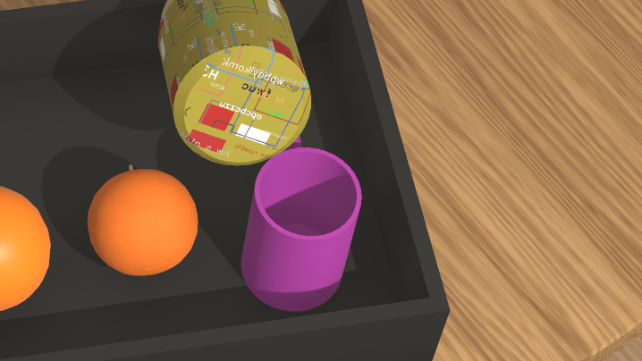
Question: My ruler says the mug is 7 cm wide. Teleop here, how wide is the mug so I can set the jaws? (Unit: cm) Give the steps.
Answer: Actual size = 7.0 cm, as given
Answer: 7.0 cm
